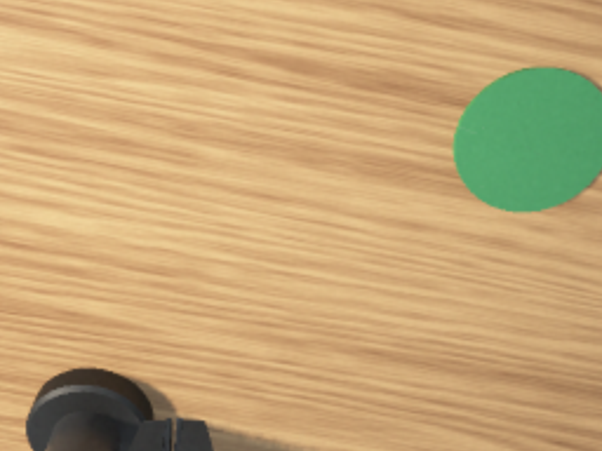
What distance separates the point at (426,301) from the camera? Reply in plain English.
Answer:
It's about 0.45 m away.
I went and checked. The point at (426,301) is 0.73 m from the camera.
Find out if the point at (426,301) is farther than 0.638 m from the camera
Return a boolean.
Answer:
true
